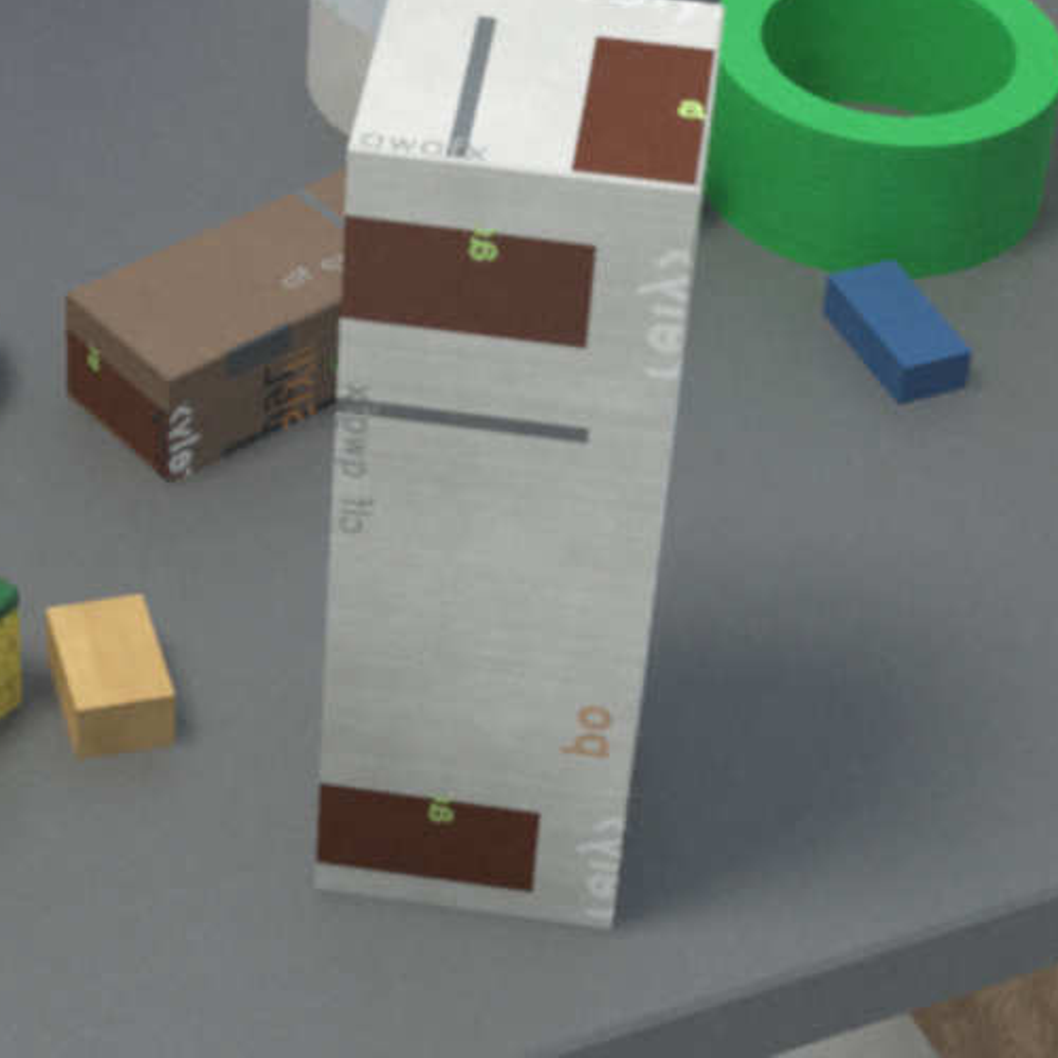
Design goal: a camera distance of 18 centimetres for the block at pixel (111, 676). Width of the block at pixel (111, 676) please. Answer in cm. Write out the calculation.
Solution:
Distance ≈ 93.3 cm
Opposite edges: (57, 692), (162, 660)
Span in the image = √((162 − 57)² + (692 − 660)²) = 110 px
Focal length ≈ 3740 px
True span = distance × span in the image ÷ focal length = 93.3 × 110 ÷ 3740 = 2.7 cm
